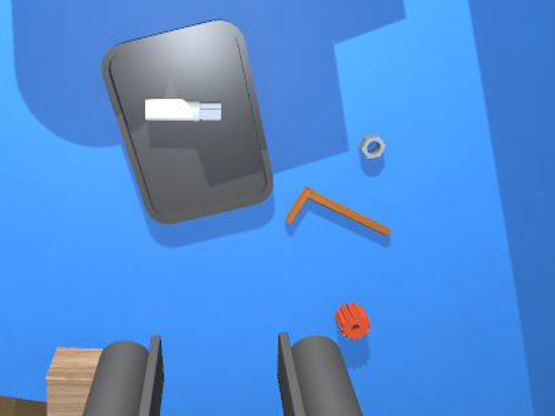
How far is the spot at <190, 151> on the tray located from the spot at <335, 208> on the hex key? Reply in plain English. 12 cm or so.
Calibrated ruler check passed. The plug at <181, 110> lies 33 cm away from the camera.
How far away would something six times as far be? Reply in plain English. It works out to 198 cm.
